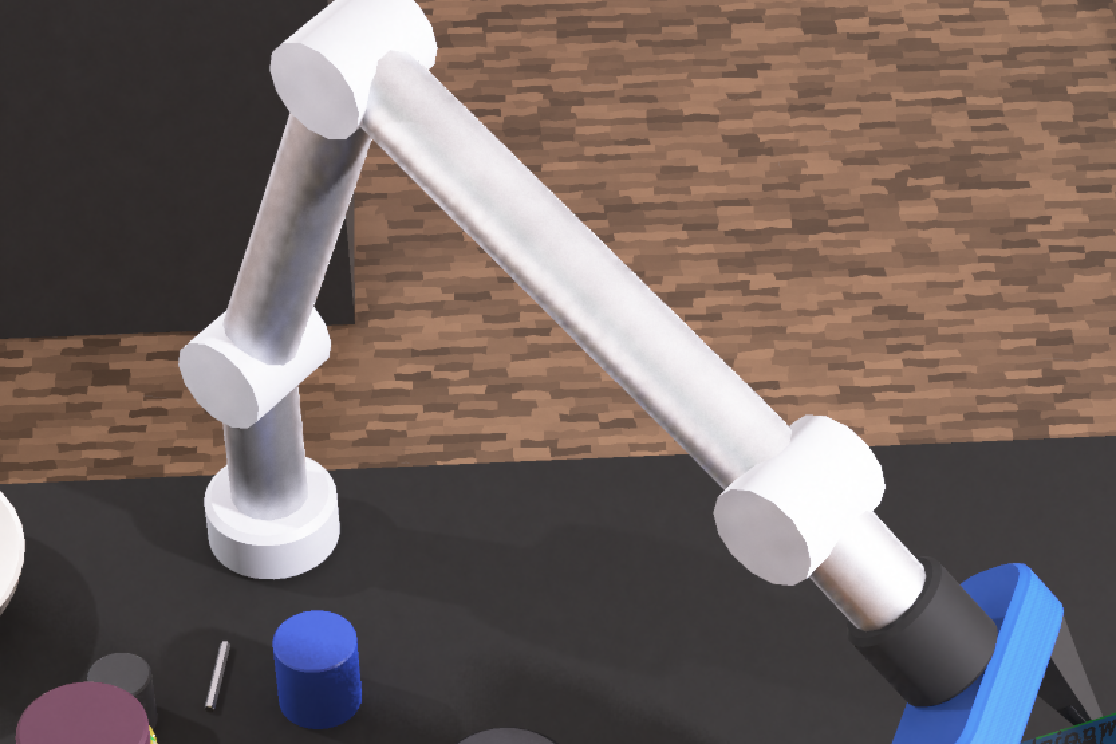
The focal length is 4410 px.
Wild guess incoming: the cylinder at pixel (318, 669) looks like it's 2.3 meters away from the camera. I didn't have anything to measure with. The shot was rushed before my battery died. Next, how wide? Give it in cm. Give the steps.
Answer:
Distance from the camera: about 234.4 cm
Edge pixels: (276, 674), (358, 665)
Apparent size = sqrt((358 - 276)^2 + (674 - 665)^2) = 82 px
True size = distance from the camera * apparent size / focal length = 234.4 * 82 / 4410 = 4.4 cm
